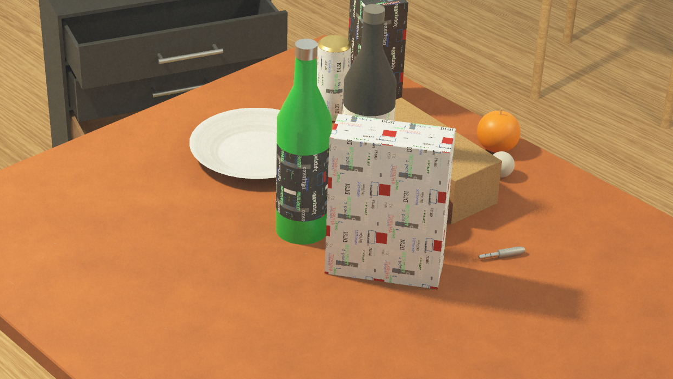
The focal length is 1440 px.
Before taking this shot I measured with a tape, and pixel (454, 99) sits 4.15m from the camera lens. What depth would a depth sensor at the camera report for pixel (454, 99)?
4.15m

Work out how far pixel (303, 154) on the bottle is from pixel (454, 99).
~2.24m

